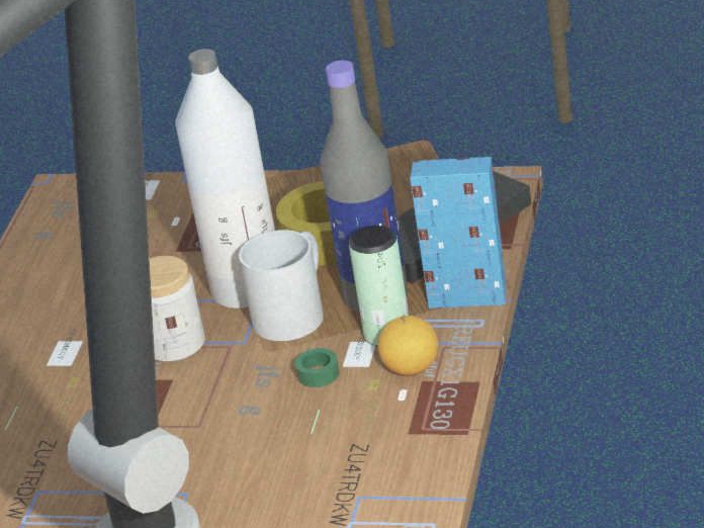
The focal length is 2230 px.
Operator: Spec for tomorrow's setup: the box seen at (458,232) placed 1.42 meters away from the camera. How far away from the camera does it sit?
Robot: approximately 2.48 meters
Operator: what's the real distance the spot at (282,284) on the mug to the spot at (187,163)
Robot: approximately 0.18 meters
